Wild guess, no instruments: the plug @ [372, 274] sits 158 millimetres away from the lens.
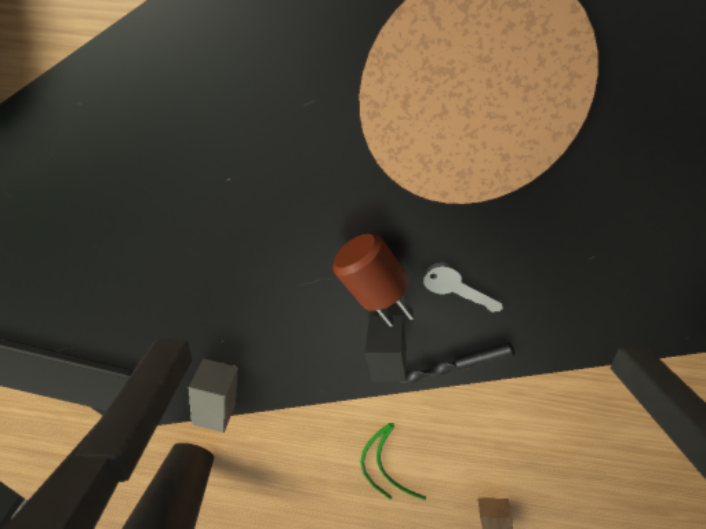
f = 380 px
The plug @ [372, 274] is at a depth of 181 millimetres.
